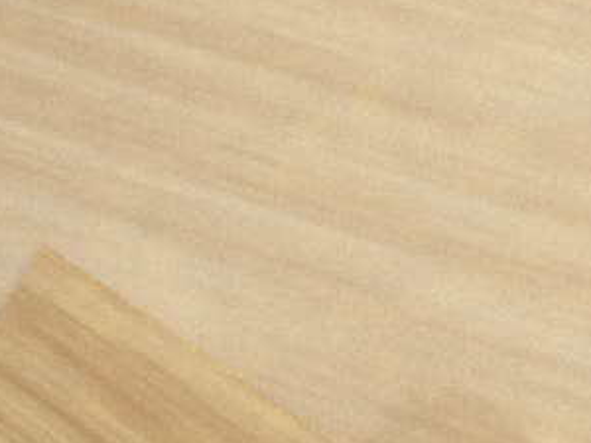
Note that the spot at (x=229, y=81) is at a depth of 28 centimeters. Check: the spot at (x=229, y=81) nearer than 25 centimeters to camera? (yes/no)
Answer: No.
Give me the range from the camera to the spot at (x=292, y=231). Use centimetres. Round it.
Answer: 28
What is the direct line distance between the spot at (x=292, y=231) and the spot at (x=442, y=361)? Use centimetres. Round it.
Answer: 5
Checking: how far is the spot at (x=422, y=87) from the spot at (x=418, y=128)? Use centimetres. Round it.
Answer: 1
